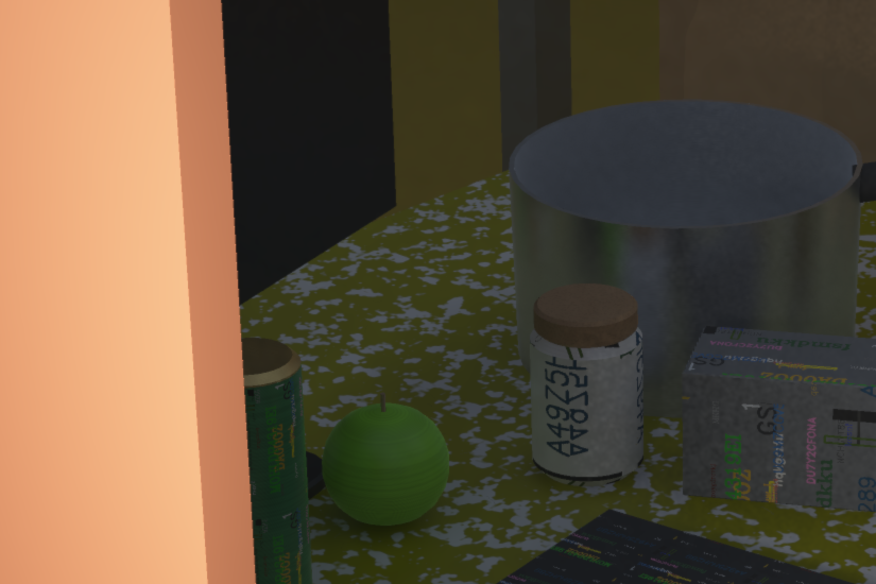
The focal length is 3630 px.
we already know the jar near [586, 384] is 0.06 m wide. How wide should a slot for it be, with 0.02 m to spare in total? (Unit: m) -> That comes to 0.08 m.
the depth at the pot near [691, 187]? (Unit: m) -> The depth is 2.2 m.
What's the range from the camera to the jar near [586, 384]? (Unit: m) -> 1.94 m from the camera.
